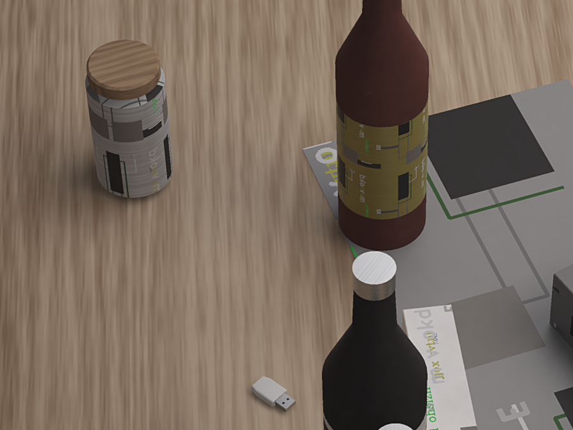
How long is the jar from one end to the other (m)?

0.14m

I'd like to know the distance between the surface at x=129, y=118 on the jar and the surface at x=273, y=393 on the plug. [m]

0.27m

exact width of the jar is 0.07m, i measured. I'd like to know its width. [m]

0.07m

